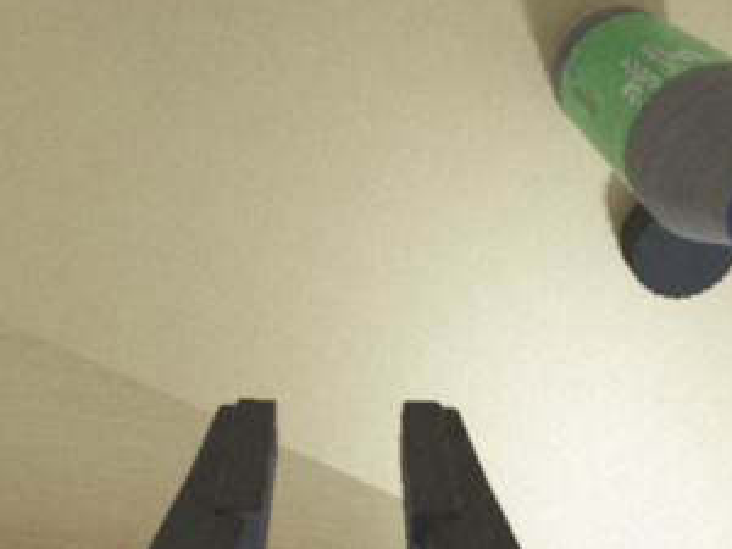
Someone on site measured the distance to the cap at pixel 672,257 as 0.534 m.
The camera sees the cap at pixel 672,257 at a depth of 0.534 m.
